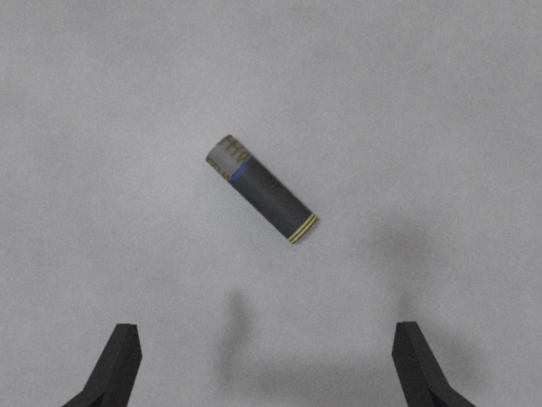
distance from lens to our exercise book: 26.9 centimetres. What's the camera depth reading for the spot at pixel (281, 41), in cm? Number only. 26.9
